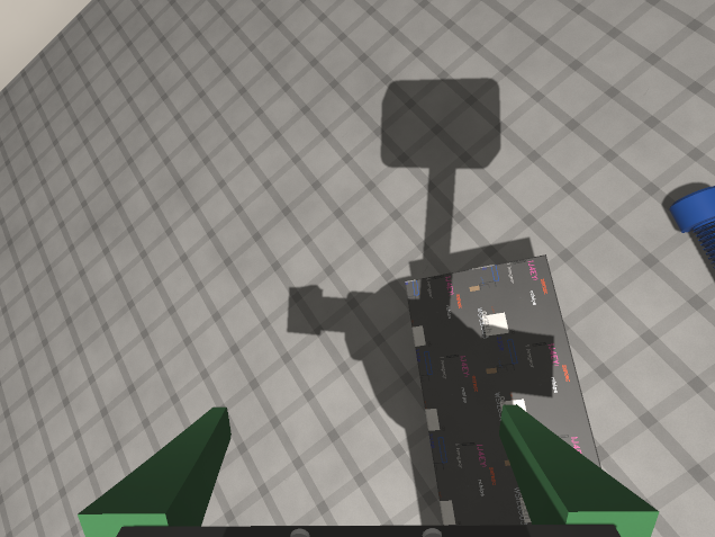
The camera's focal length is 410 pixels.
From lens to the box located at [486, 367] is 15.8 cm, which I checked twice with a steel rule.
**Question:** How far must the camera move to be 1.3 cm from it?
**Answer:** That comes to 14.5 cm.

